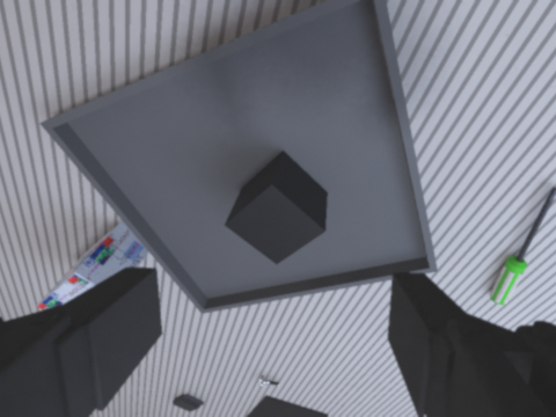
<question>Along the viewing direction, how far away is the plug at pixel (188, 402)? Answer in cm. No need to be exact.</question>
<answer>51</answer>
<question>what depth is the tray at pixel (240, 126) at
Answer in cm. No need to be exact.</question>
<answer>24</answer>
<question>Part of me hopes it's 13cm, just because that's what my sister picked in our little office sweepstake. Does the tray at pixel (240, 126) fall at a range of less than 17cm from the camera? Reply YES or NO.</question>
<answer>NO.</answer>
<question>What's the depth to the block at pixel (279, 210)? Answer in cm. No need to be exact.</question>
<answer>21</answer>
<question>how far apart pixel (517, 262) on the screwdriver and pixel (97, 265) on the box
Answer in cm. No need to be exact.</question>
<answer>35</answer>
